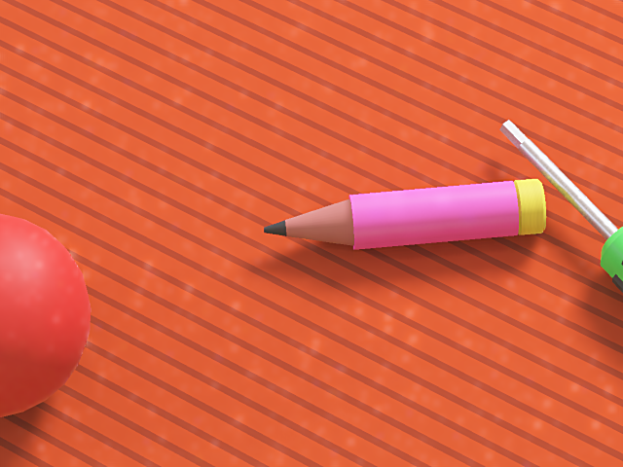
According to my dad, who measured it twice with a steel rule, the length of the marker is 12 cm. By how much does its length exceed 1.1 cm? That comes to 10.9 cm.
